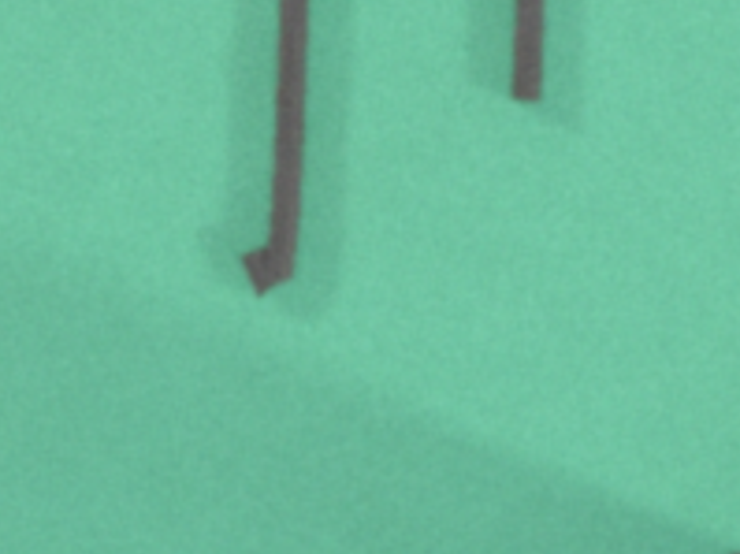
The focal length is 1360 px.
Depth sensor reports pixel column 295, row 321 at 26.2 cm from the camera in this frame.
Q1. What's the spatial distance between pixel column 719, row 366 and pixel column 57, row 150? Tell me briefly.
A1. 13.2 cm

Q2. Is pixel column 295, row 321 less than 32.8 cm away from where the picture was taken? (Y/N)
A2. Y

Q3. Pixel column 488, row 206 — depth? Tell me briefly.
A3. 25.7 cm.

